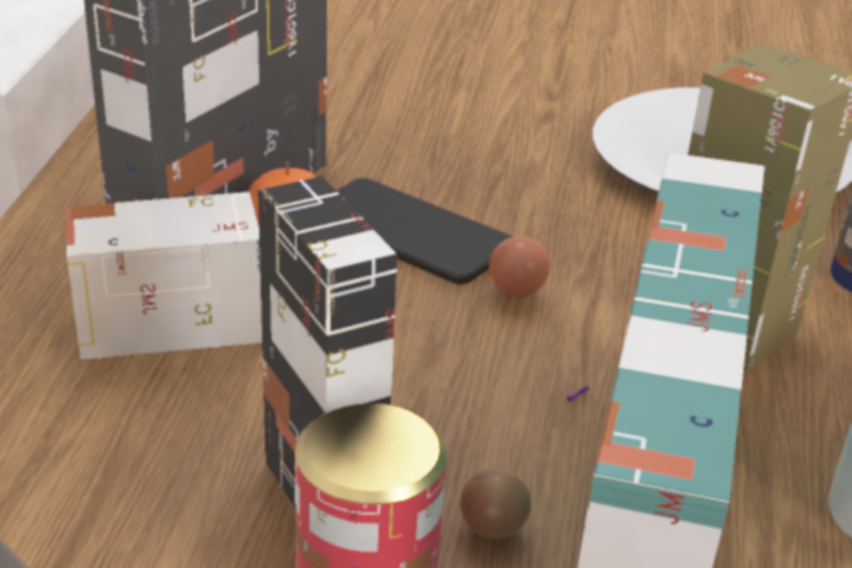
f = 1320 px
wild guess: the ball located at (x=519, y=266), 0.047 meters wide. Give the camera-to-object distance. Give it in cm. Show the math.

True size ≈ 4.1 cm
Edges: (497, 288), (540, 246)
Size in the image = √((540 - 497)² + (288 - 246)²) = 60 px
Depth = focal length × true size / size in the image = 1320 × 4.1 / 60 = 90.2 cm
